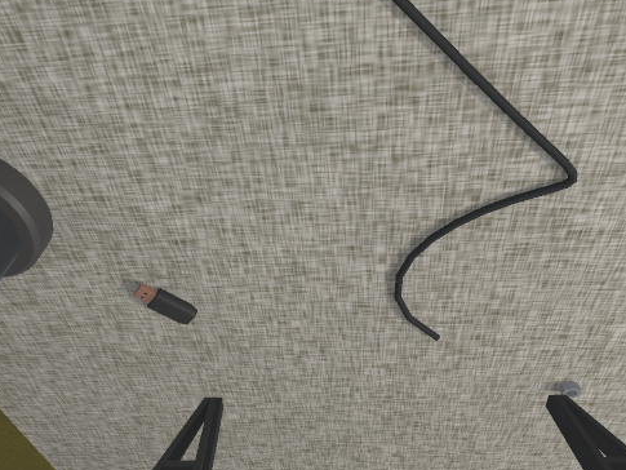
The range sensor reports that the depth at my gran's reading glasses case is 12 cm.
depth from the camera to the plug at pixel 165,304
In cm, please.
About 33.7 cm
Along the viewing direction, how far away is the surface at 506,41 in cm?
About 22.5 cm
